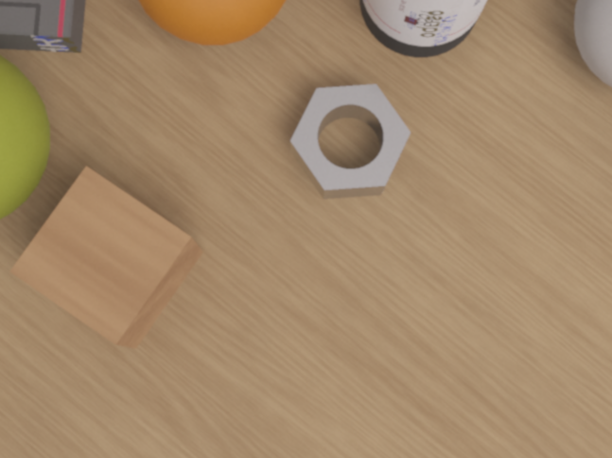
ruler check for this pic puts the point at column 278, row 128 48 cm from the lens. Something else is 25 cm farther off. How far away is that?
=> That comes to 73 cm.
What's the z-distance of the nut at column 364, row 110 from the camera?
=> The depth is 46.2 cm.
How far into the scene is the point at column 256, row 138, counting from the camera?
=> 47.9 cm from the camera.
